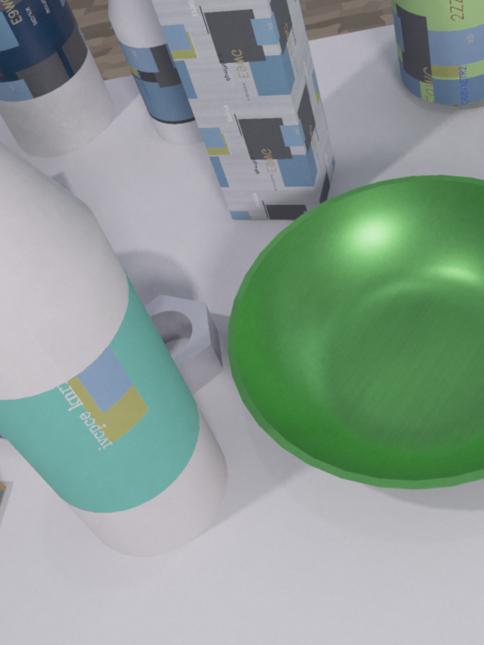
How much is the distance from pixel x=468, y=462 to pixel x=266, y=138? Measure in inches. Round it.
6 in
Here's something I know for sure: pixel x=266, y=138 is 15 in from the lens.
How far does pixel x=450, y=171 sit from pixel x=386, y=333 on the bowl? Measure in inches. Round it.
4 in
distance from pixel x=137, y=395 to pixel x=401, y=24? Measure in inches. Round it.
10 in
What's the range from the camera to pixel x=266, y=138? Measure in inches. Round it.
15 in
